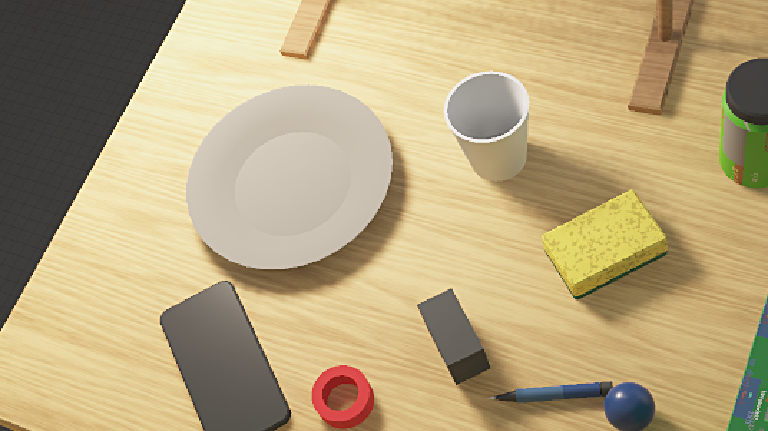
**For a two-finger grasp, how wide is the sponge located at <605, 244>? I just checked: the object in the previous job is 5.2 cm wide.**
Edge to edge, the sponge located at <605, 244> spans 6.3 cm.

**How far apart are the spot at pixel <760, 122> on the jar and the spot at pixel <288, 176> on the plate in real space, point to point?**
A straight line from the spot at pixel <760, 122> on the jar to the spot at pixel <288, 176> on the plate would be 43.2 cm long.

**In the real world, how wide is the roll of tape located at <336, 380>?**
Measured across, the roll of tape located at <336, 380> comes to 5.4 cm.

